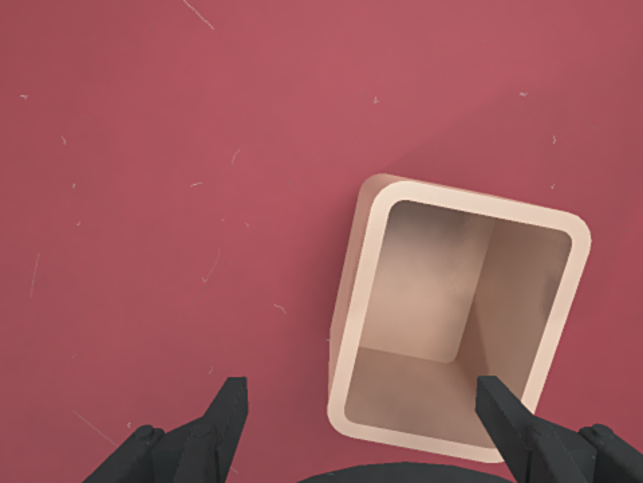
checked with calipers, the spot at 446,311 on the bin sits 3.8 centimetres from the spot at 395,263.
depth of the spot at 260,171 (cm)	19.8
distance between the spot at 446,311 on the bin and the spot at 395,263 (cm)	3.8
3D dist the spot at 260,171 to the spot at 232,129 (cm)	2.4
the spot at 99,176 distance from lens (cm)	20.2
